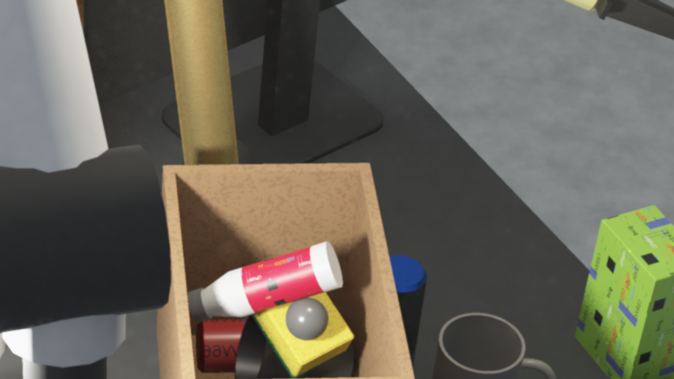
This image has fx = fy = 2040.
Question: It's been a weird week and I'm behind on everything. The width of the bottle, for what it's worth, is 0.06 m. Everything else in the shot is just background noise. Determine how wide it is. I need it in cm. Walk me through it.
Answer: Real size = 6.0 cm (your figure)
There's nothing to calculate: the width is 6.0 cm.
